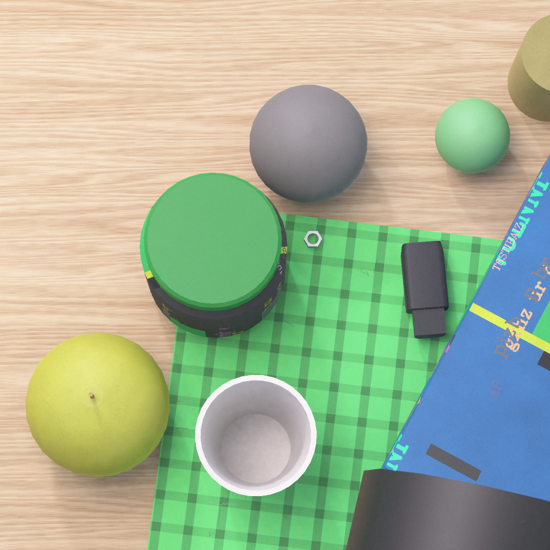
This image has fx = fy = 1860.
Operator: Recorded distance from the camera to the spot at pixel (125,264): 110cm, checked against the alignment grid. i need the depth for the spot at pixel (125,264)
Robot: 110cm
